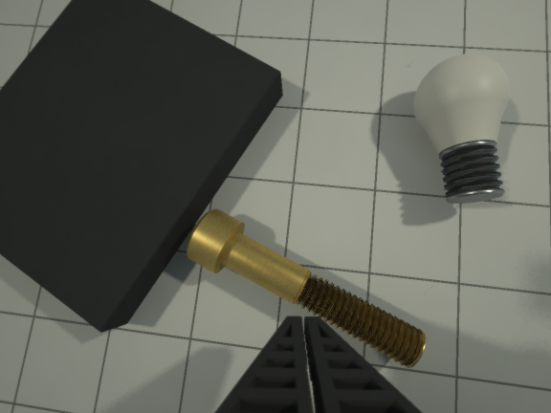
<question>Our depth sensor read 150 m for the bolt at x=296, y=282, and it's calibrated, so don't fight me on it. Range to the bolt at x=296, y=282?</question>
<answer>Roughly 152 millimetres. The 150 m figure must have the wrong number or unit.</answer>
